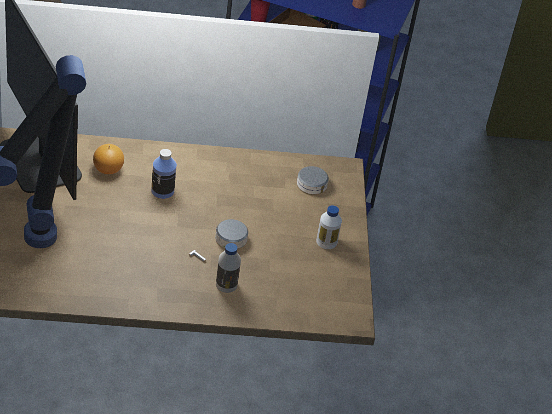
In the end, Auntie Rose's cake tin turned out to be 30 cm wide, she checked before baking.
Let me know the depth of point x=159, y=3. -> Roughly 589 cm from the viewpoint.
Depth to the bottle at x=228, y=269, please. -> 335 cm from the camera.
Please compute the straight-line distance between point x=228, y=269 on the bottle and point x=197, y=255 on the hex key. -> My estimate is 16 cm.
